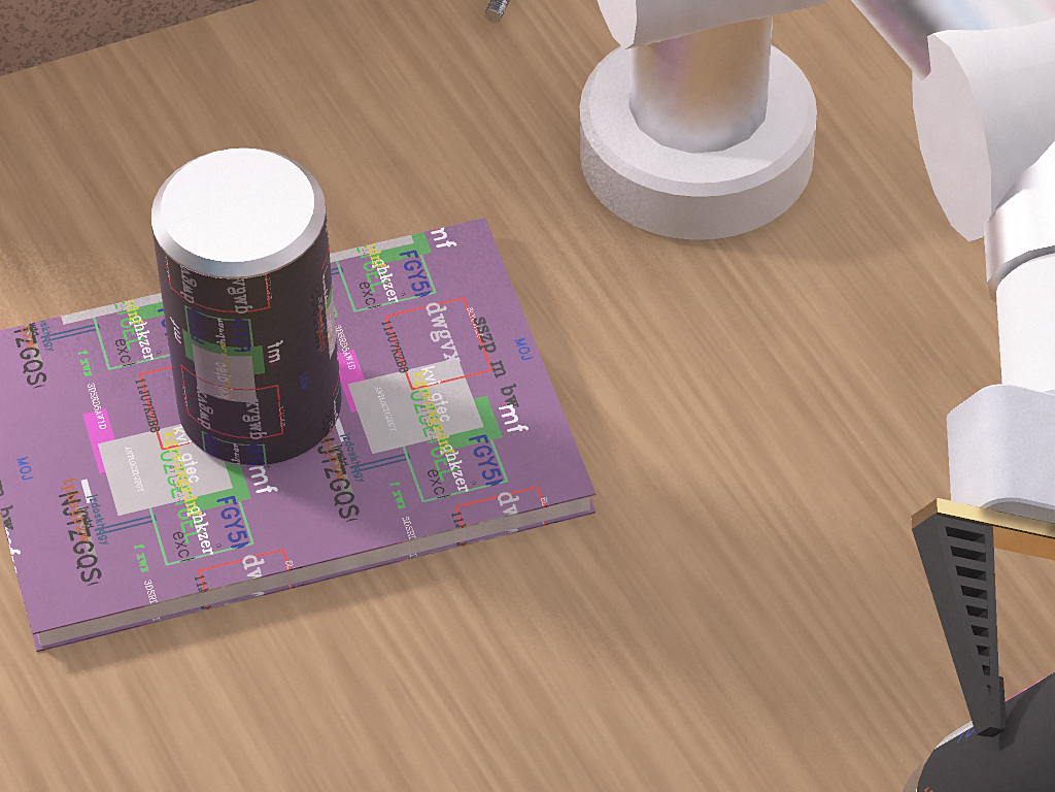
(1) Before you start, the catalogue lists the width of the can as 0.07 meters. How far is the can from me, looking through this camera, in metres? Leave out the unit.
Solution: 1.4
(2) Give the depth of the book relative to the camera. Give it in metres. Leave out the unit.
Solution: 1.47
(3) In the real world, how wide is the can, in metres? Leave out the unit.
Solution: 0.07
